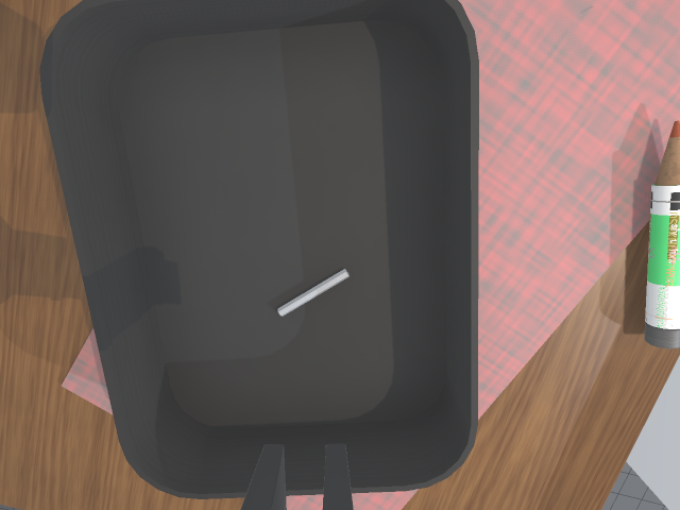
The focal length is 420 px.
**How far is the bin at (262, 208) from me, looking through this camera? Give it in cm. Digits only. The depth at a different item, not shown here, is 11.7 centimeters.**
23.9

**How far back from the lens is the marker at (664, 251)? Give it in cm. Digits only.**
22.6

